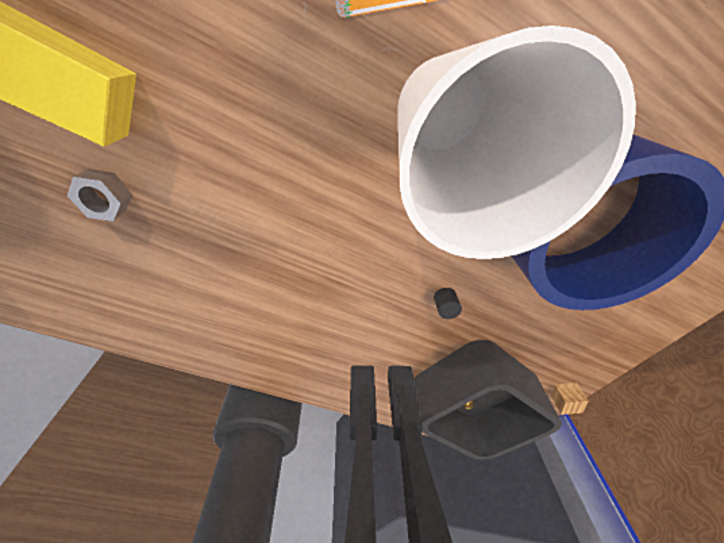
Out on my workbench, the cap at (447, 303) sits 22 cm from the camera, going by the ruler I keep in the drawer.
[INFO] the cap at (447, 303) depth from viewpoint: 22 cm.
